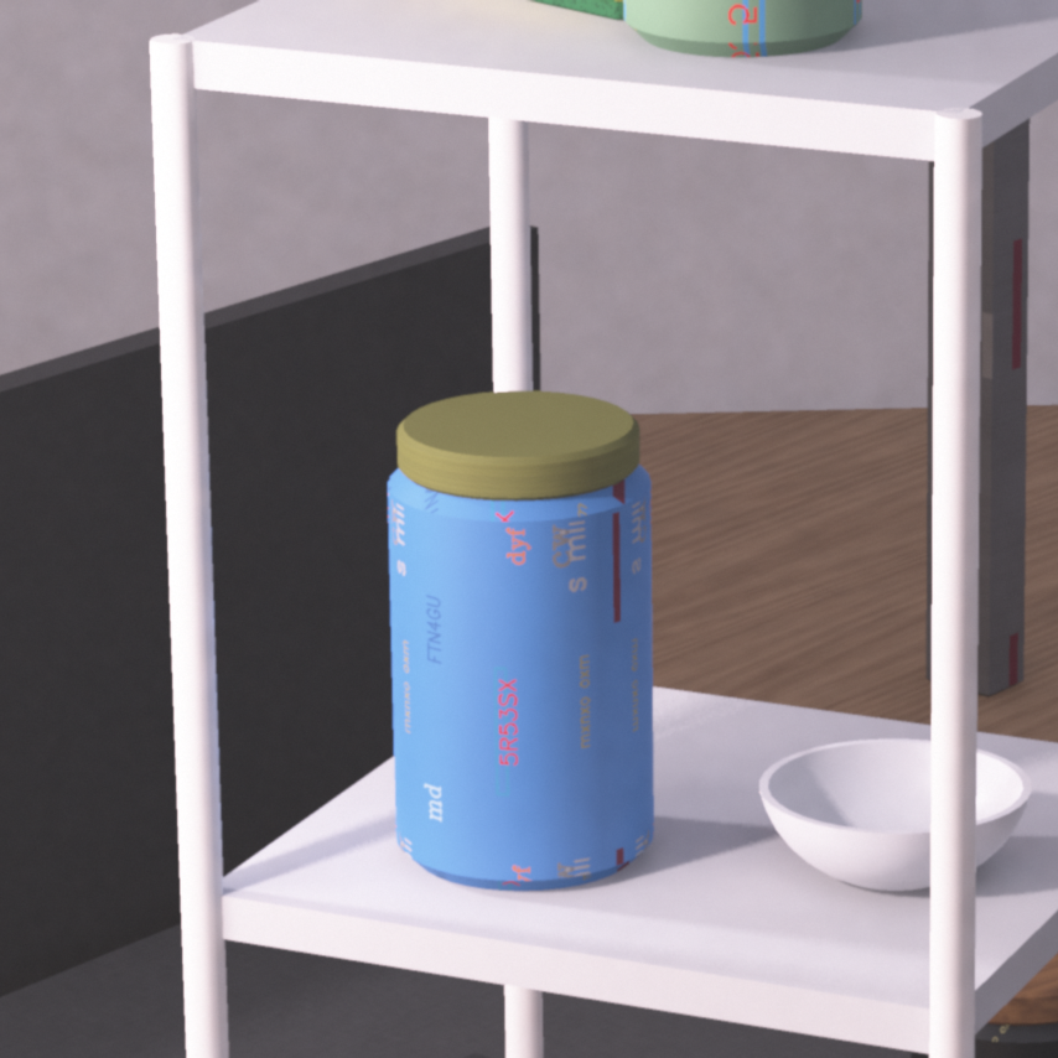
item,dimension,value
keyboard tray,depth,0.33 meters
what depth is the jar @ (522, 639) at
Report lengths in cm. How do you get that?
Real size ≈ 16.6 cm
Edges: (518, 390), (523, 890)
Apparent size = √((523 − 518)² + (890 − 390)²) = 500 px
Focal length ≈ 5890 px
Distance = focal length × real size / apparent size = 5890 × 16.6 / 500 = 195.5 cm
